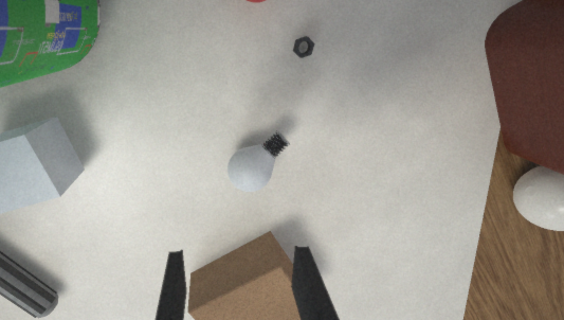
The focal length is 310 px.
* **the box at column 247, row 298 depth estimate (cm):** 19.5
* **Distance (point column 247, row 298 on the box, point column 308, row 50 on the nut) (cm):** 15.2
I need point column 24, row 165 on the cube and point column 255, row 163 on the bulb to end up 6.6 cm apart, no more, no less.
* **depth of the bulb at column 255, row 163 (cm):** 17.6
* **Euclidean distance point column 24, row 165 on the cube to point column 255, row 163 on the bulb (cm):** 11.9
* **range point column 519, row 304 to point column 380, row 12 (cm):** 28
